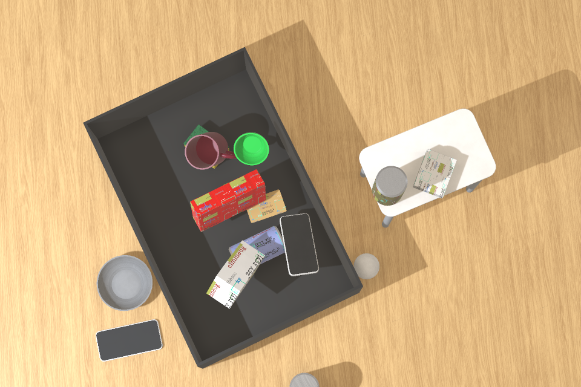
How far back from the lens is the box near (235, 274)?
9.3 ft
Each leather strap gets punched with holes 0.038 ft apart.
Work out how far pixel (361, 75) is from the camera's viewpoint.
10.1 ft
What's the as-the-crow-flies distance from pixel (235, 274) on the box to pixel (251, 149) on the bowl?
1 ft
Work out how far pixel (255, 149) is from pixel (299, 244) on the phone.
0.8 ft
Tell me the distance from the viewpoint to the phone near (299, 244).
9.7 ft
